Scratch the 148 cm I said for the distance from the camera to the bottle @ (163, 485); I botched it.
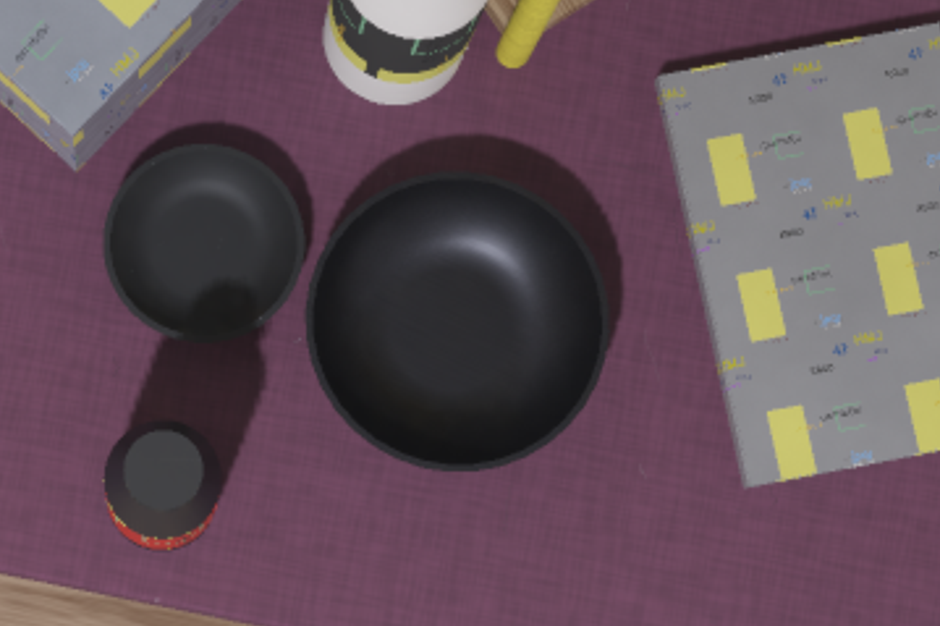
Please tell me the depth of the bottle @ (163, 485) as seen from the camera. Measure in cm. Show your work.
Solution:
Actual size: about 4.3 cm
Opposite edges: (106, 485), (218, 485)
Apparent size = 218 - 106 = 112 px
Focal length: about 3040 px
Depth = focal length * actual size / apparent size = 3040 * 4.3 / 112 = 116.7 cm
